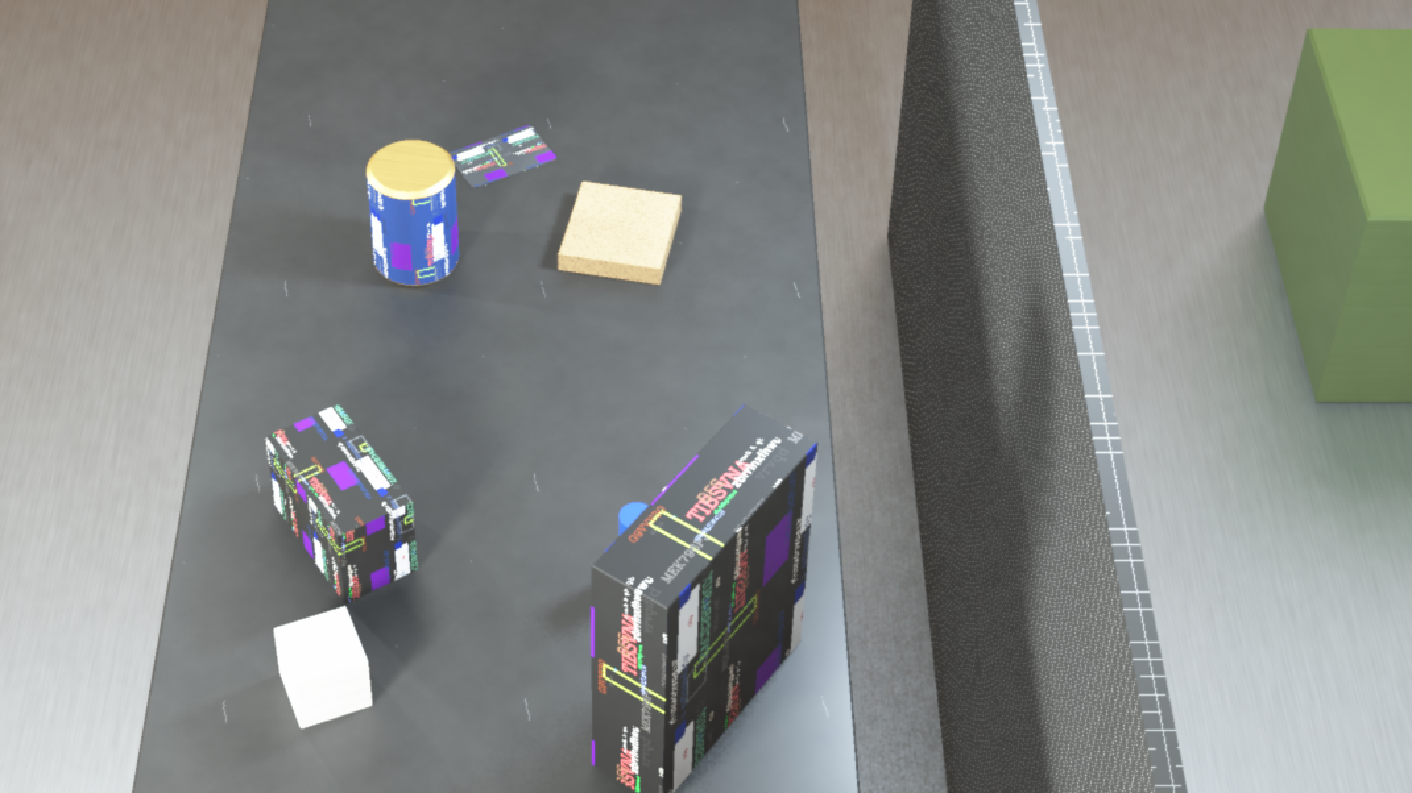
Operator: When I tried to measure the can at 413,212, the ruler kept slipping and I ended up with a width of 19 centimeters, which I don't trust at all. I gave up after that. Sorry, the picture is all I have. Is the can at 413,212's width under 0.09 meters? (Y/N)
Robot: Y
